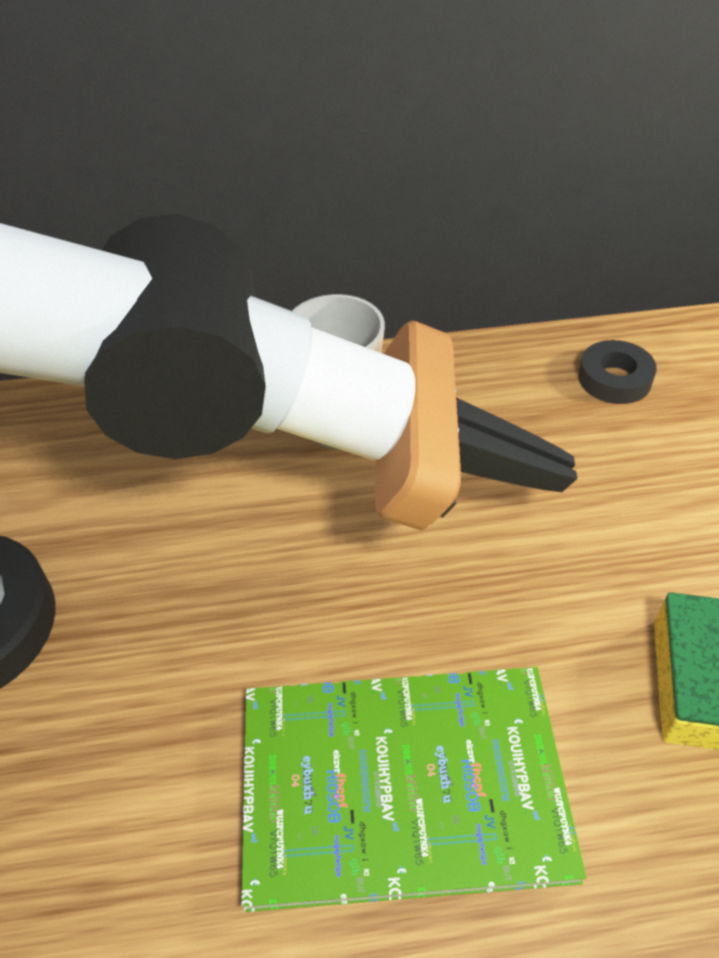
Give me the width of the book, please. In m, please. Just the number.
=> 0.134
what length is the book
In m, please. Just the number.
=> 0.196
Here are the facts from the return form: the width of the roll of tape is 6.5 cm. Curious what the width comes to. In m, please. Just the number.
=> 0.065
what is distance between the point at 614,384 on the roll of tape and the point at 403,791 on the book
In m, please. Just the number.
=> 0.408
